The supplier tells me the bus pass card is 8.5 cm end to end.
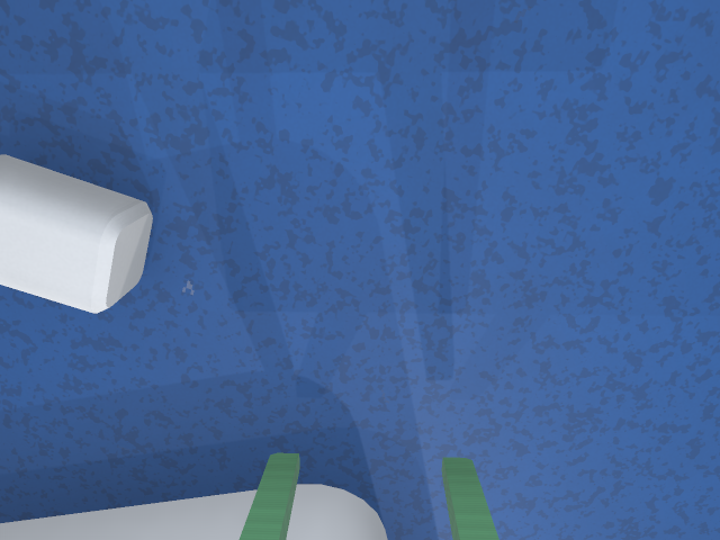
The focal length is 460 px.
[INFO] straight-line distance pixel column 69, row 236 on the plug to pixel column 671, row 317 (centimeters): 14.1
